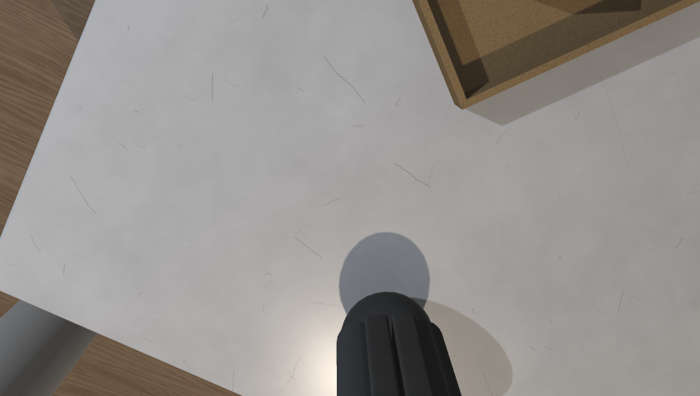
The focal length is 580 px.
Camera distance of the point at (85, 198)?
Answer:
roughly 411 mm
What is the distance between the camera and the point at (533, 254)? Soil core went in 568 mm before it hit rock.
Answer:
roughly 434 mm
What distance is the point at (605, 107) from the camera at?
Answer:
roughly 402 mm
